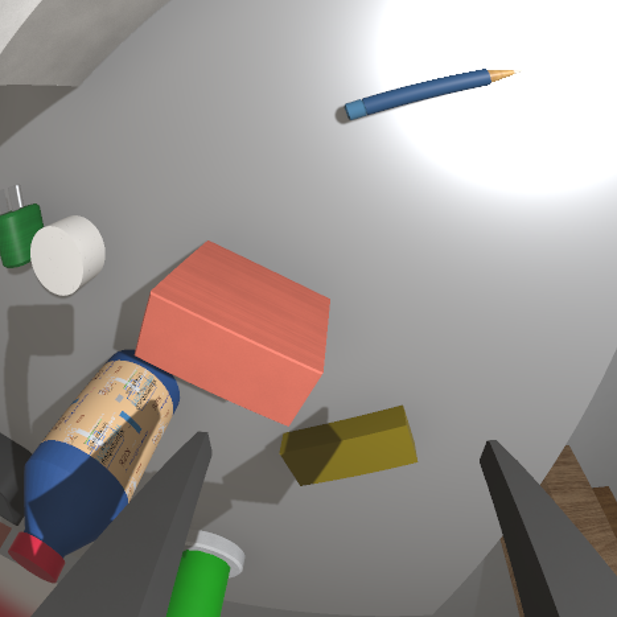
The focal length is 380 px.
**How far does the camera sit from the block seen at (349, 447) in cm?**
Approx. 25 centimeters.

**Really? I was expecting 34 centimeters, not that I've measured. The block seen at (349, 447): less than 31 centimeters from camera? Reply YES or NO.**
YES.

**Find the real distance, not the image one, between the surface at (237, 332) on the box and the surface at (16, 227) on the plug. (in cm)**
Approx. 17 centimeters.

